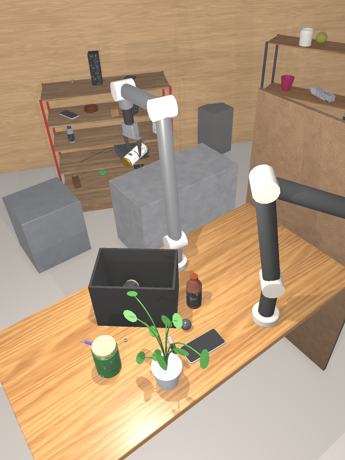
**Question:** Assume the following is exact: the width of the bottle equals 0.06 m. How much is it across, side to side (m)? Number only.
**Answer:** 0.06

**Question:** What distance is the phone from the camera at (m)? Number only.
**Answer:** 1.54

